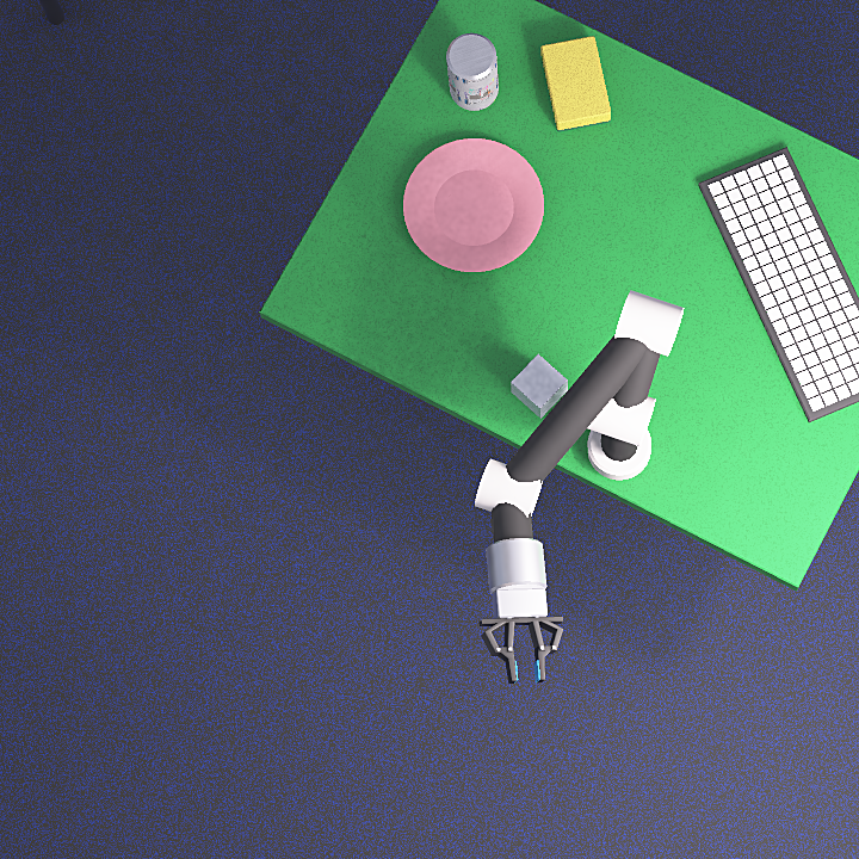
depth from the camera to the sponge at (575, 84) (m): 3.84
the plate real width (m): 0.19
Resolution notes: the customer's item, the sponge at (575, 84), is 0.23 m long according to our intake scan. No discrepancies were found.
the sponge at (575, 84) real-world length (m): 0.23
